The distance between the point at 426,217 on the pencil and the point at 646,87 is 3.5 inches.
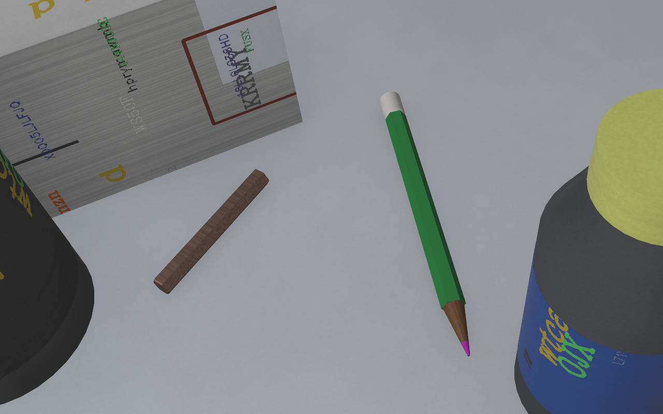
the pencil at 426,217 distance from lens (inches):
8.2
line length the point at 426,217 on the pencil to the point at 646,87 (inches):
3.5
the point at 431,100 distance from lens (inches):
9.6
